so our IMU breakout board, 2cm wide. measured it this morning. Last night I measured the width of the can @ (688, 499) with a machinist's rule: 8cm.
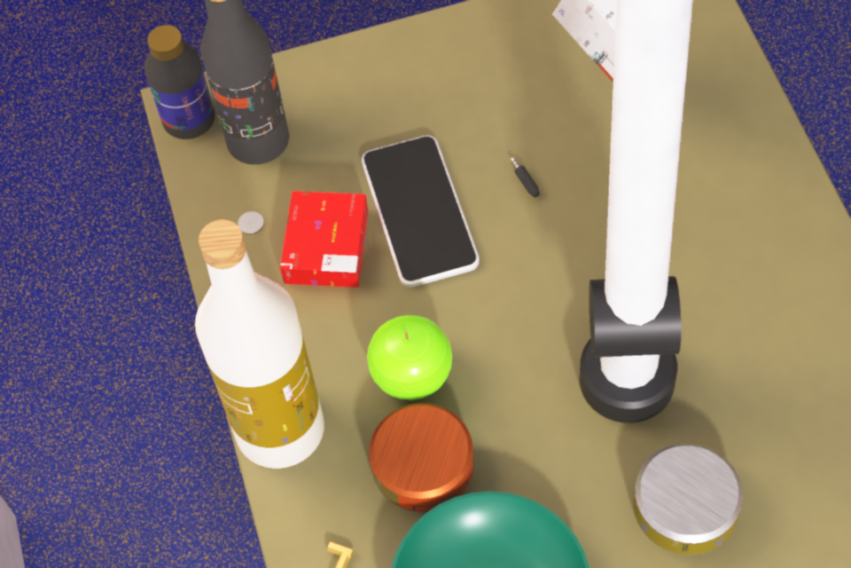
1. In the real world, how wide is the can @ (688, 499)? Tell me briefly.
No need to estimate: it's 8cm.
